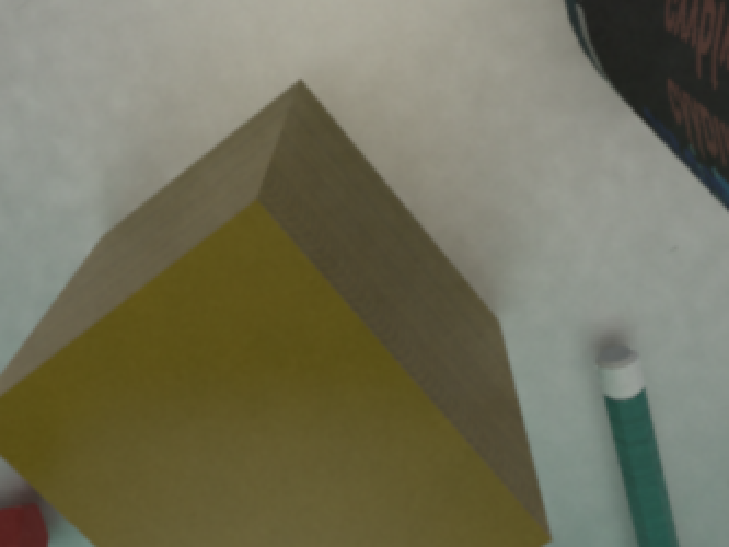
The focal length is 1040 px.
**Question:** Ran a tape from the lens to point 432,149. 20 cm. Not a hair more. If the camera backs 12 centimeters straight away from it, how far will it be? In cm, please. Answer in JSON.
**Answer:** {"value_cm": 32}

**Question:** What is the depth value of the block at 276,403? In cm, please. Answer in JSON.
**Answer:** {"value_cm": 13.9}

